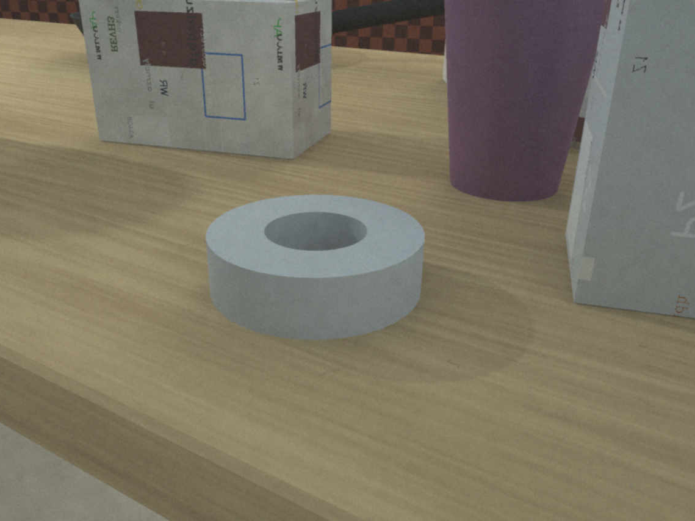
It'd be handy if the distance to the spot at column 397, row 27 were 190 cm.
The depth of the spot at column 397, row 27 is 294.1 cm.
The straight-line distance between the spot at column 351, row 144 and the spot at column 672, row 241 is 21.6 cm.
